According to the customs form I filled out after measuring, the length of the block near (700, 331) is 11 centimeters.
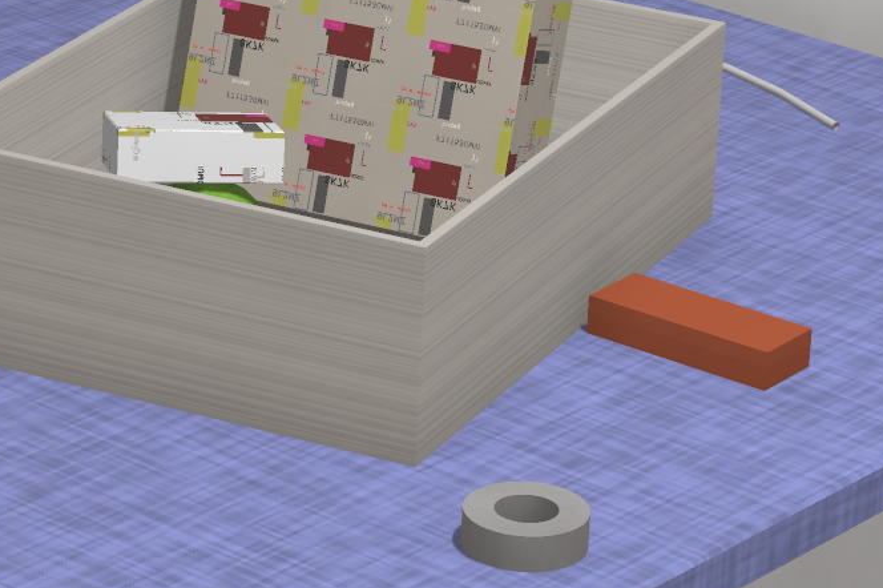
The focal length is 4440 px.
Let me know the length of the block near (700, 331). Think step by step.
Physical size = 11.0 cm (your figure)
There's nothing to calculate: the length is 11.0 cm.
